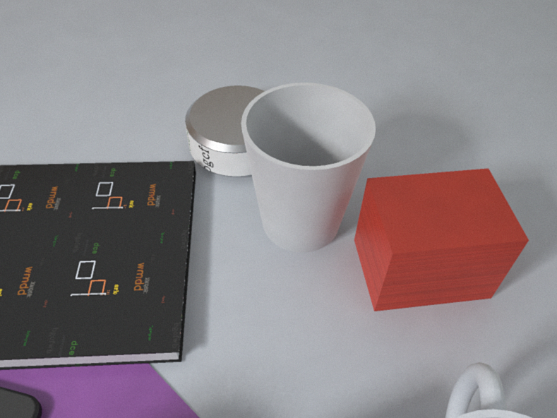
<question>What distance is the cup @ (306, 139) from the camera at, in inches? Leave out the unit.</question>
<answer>14.5</answer>
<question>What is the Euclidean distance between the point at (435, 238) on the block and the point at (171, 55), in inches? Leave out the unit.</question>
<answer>14.2</answer>
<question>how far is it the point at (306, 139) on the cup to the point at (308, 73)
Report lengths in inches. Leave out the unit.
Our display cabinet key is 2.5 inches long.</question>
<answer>6.8</answer>
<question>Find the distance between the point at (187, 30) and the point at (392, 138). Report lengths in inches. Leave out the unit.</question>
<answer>10.6</answer>
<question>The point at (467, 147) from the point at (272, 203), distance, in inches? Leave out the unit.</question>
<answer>8.4</answer>
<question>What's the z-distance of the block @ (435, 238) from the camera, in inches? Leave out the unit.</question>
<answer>11.6</answer>
